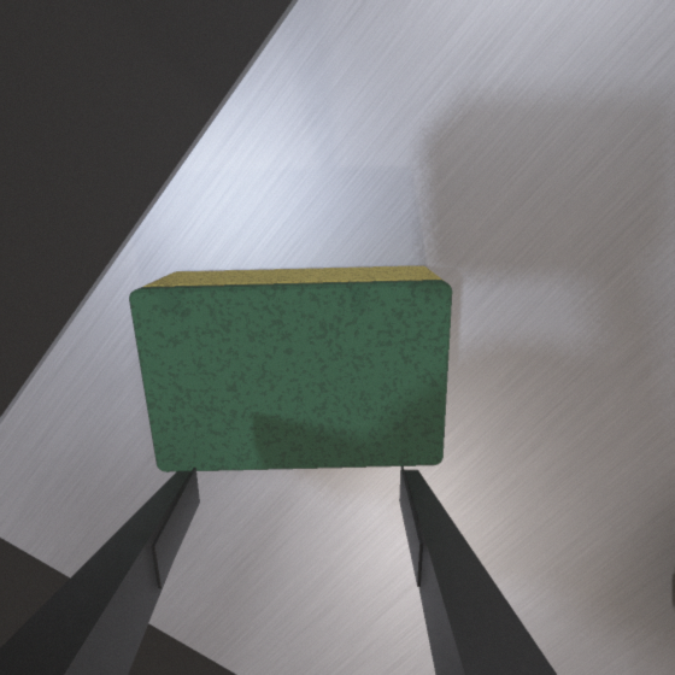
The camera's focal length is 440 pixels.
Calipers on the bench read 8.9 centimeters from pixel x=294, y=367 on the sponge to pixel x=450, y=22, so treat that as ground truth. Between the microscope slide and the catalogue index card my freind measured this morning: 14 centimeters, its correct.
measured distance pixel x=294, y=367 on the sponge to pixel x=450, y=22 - 8.9 centimeters
